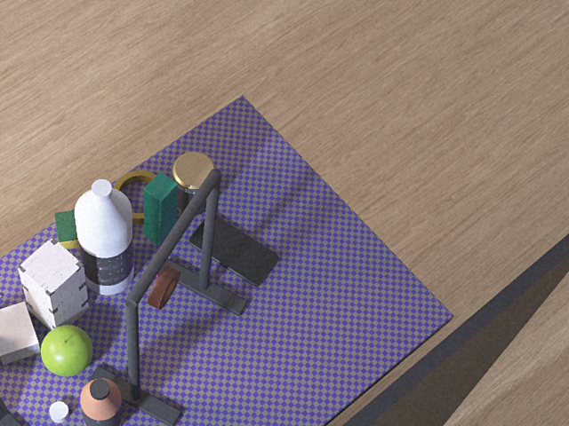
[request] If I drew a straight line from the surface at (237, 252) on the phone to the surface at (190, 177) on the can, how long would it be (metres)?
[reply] 0.16 meters
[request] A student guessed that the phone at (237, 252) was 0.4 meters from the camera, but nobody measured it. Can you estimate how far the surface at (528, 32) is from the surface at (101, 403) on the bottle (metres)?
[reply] 2 meters
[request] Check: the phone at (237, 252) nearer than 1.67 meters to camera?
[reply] nope
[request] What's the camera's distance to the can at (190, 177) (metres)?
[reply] 1.95 meters
